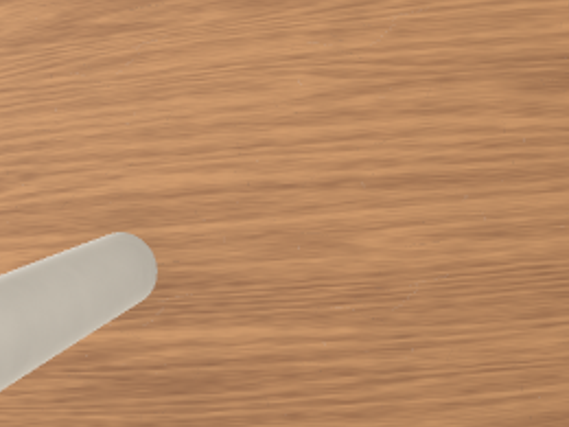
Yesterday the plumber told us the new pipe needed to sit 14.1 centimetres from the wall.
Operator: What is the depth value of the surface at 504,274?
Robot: 97.6 centimetres
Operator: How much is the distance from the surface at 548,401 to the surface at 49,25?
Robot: 75.5 centimetres
